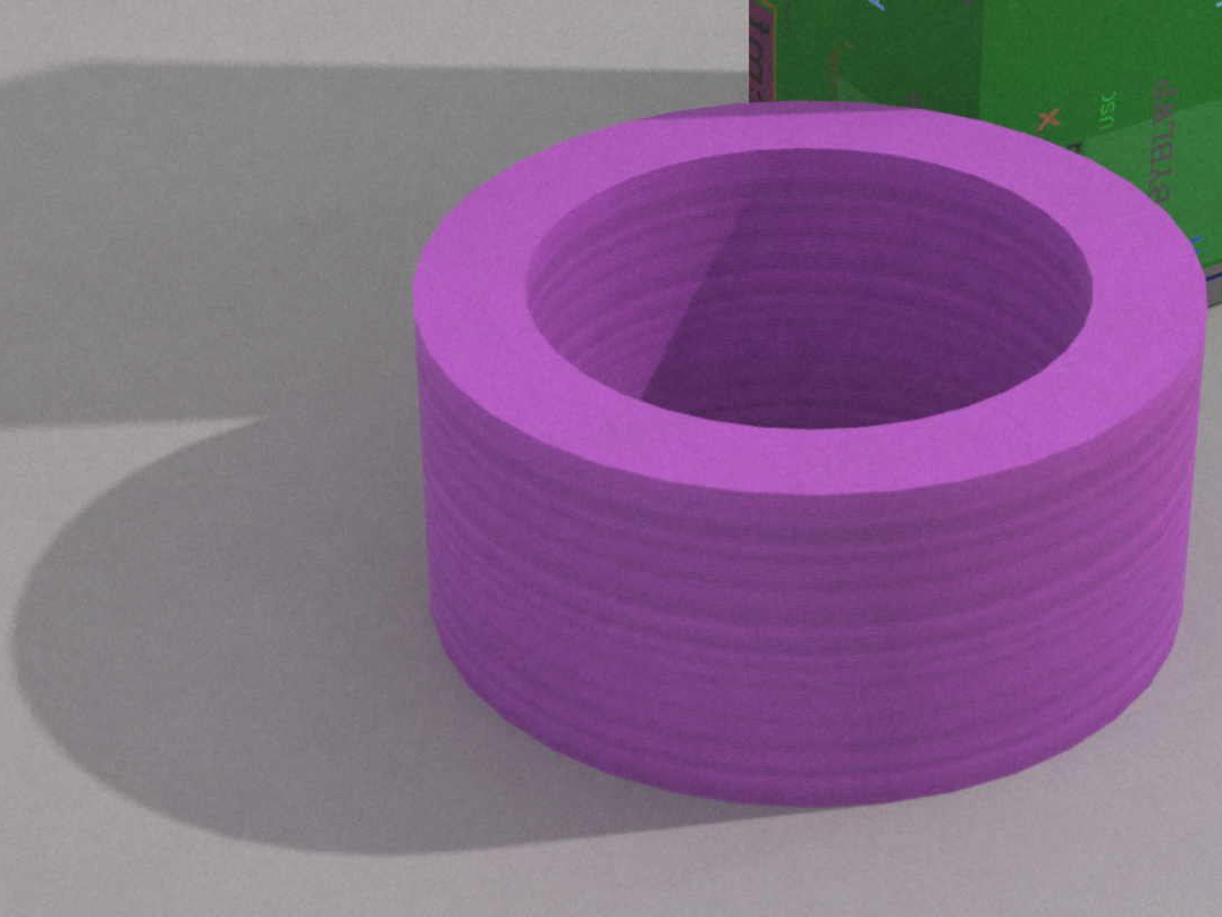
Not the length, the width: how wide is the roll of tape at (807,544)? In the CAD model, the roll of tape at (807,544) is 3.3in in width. 3.3in
